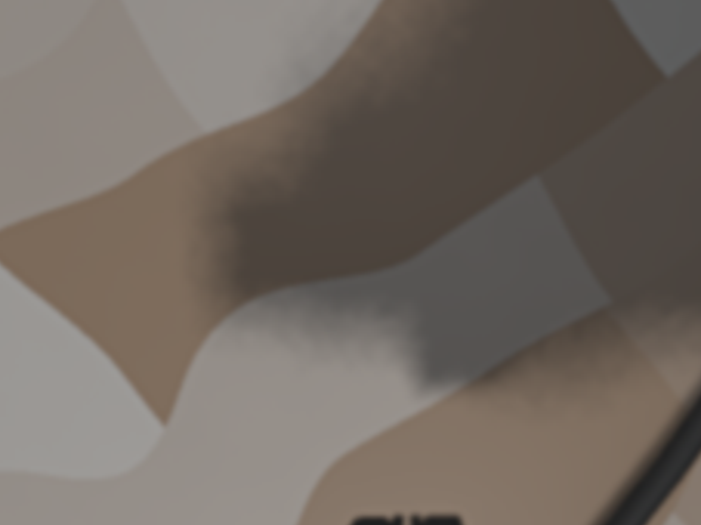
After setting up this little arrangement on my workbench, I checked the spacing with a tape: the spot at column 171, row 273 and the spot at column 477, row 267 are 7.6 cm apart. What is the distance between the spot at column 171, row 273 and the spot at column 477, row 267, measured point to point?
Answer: Straight-line distance, the spot at column 171, row 273 to the spot at column 477, row 267: 7.6 cm.
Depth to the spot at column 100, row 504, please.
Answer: The camera is separated from the spot at column 100, row 504 by 16.2 cm.
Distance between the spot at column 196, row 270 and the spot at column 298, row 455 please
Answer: The spot at column 196, row 270 and the spot at column 298, row 455 are 5.3 cm apart.
